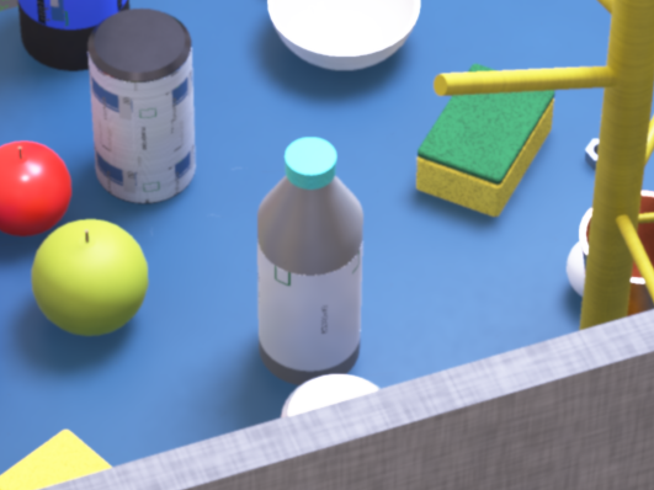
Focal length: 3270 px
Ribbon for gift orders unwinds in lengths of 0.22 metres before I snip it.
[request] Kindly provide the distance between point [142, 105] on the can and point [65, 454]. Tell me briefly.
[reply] About 0.25 metres apart.
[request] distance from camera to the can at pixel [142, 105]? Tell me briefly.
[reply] About 2.07 metres from the camera.
